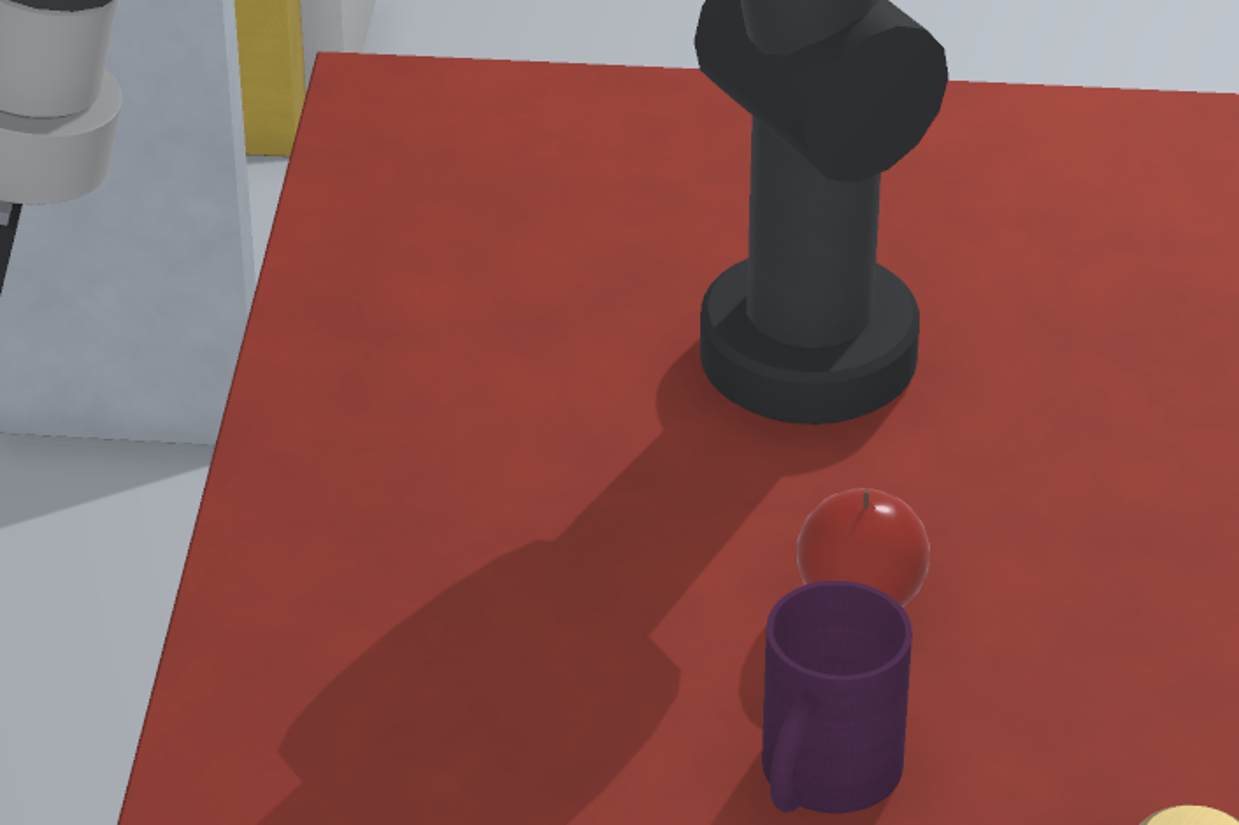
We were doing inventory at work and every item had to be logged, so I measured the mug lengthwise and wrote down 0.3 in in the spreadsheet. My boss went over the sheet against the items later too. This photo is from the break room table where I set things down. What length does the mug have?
I think there's been a mix-up: it looks like 0.3 ft, not 0.3 in.
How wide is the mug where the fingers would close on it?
Roughly 0.2 ft
